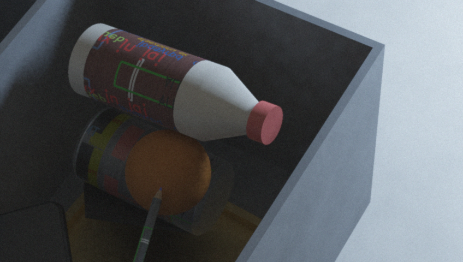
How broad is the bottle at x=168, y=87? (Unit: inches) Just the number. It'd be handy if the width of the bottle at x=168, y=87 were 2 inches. 2.3
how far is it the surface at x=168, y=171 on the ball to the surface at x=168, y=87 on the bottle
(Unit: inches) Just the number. 2.5
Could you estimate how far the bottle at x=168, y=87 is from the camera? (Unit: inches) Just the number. 38.5
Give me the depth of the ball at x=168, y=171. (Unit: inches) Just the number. 38.6
